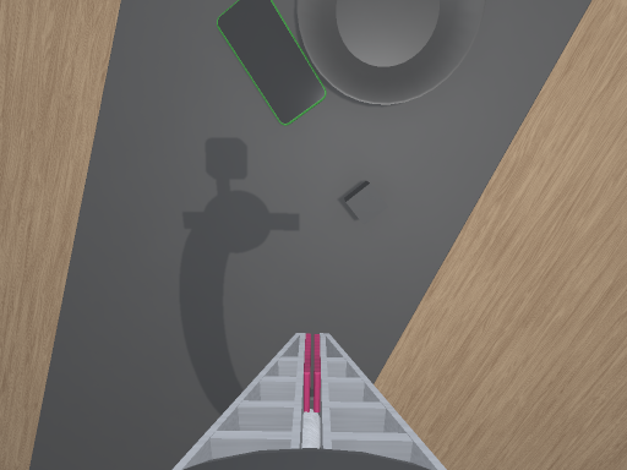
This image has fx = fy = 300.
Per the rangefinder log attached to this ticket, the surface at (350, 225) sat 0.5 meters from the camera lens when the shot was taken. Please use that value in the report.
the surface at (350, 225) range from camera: 0.5 meters
